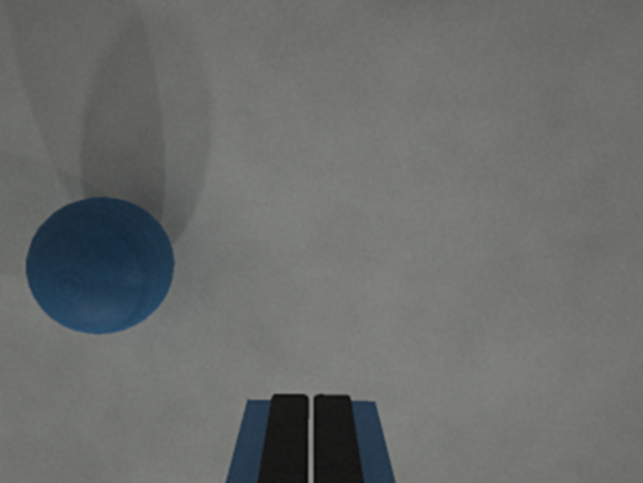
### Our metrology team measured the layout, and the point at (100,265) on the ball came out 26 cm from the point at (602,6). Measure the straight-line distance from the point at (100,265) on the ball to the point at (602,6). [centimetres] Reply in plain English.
Based on your figure, 26 cm.

